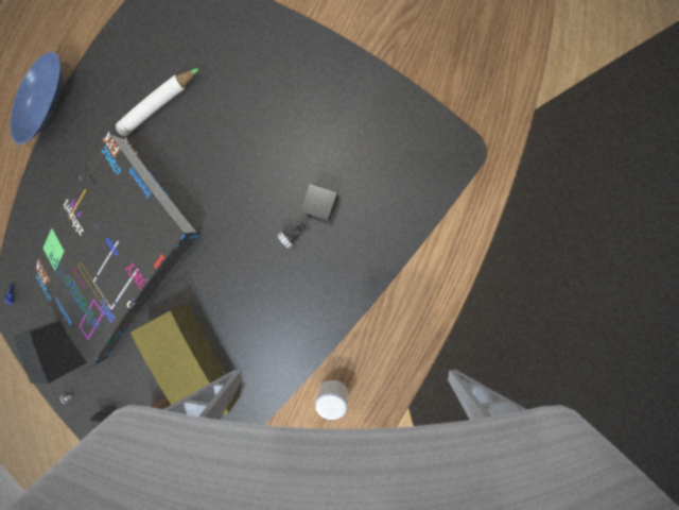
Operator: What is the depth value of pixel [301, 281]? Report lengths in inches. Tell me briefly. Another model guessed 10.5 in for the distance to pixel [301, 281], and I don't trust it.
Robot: Around 9.5 in.
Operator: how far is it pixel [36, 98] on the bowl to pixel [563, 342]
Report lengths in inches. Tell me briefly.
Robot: About 29.7 in.
